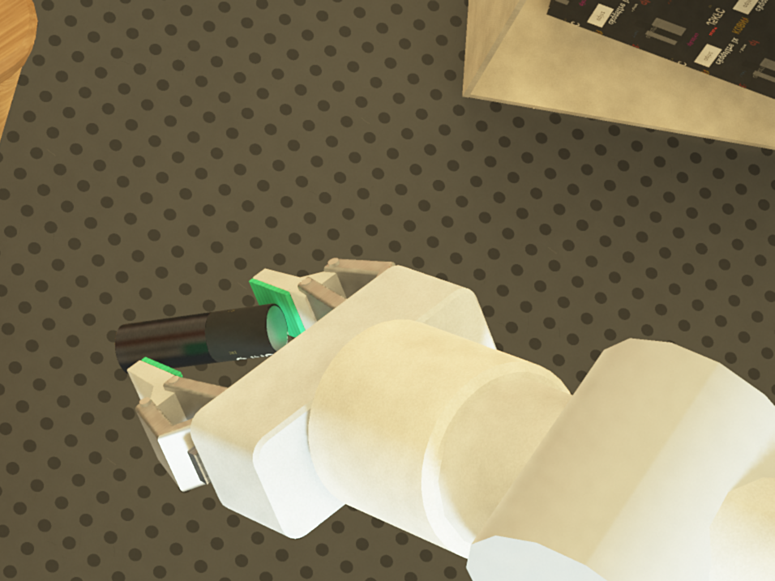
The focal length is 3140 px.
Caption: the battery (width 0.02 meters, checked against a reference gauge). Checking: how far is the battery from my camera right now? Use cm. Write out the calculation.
Actual size ≈ 2.0 cm, as given
Edge pixels: (197, 313), (204, 364)
Apparent size = √((204 − 197)² + (364 − 313)²) = 51 px
Distance = focal length × actual size / apparent size = 3140 × 2.0 / 51 = 123.1 cm
